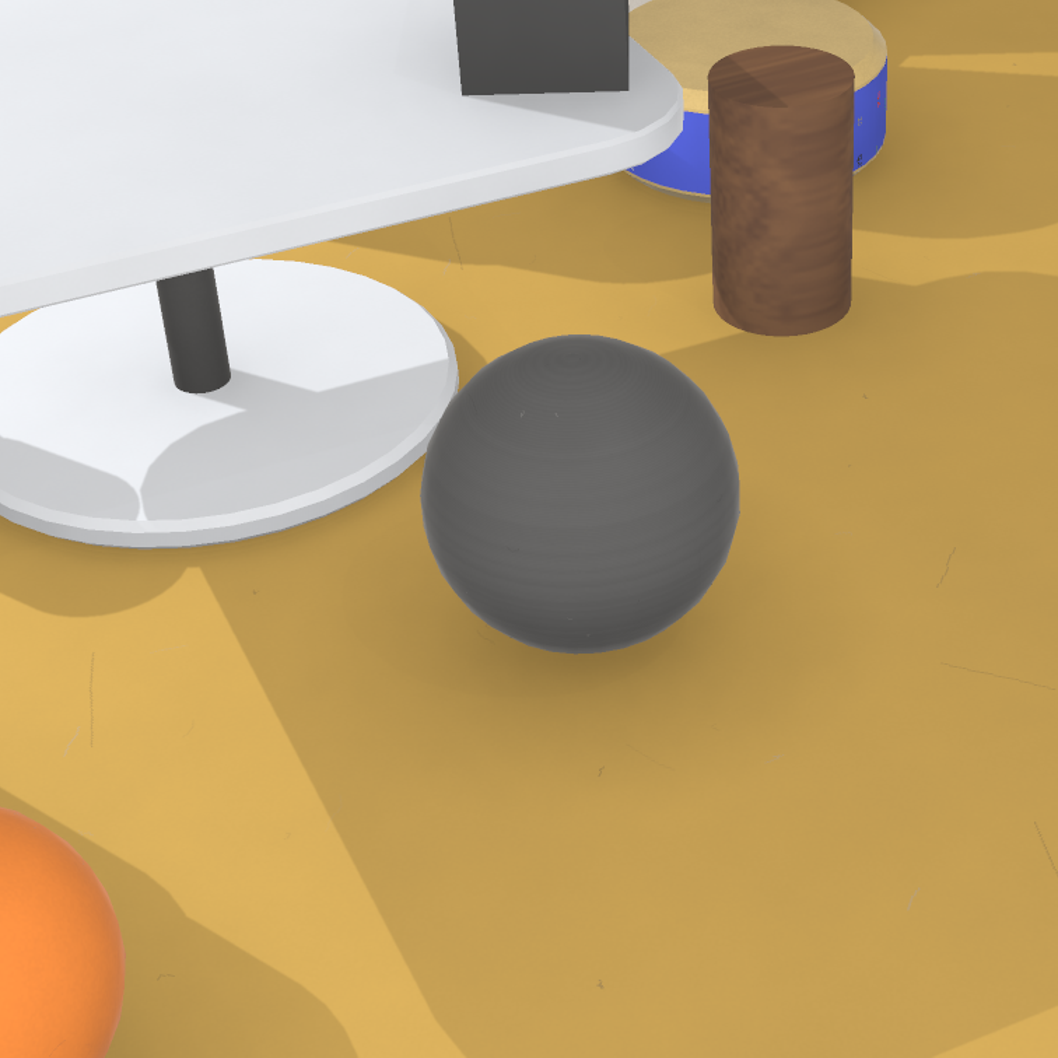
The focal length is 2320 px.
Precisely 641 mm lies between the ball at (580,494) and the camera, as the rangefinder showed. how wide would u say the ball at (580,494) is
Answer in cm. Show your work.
Depth = 64.1 cm (given)
Opposite edges: (420, 494), (739, 494)
Apparent span = 739 − 420 = 319 px
Physical span = depth × apparent span ÷ focal length = 64.1 × 319 ÷ 2320 = 8.8 cm
